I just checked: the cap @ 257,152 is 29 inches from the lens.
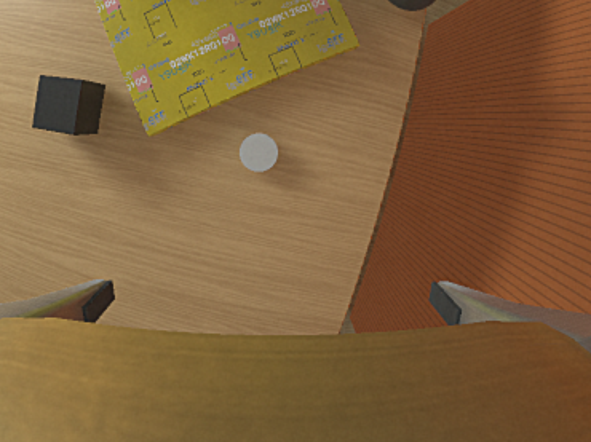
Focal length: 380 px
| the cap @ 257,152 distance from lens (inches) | 29 |
